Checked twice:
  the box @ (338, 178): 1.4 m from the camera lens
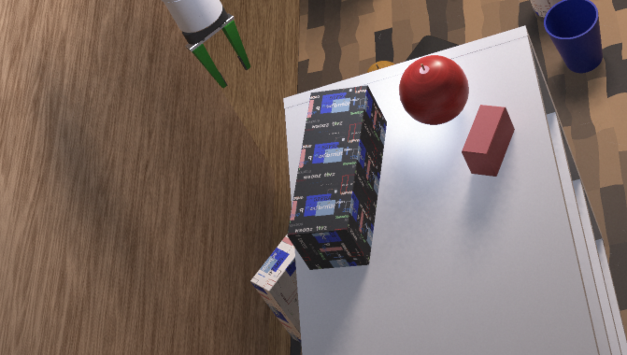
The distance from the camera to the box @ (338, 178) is 1.4 m.
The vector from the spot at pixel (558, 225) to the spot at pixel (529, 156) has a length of 0.1 m.
